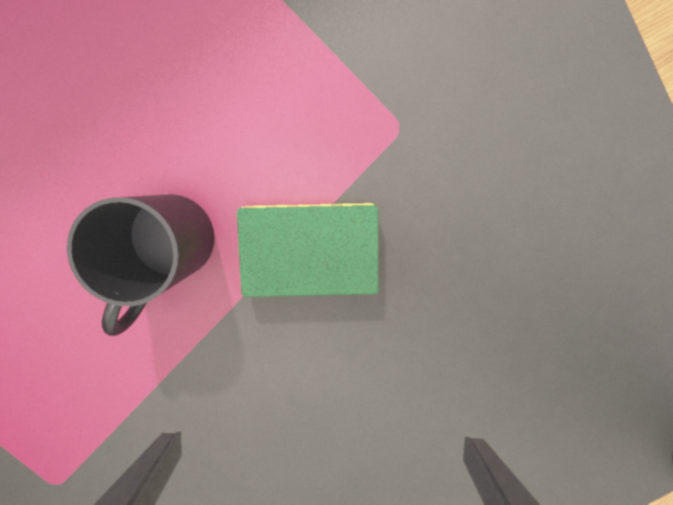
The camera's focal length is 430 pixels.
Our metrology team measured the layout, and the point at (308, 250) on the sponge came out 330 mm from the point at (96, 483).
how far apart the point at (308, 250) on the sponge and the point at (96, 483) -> 330 mm
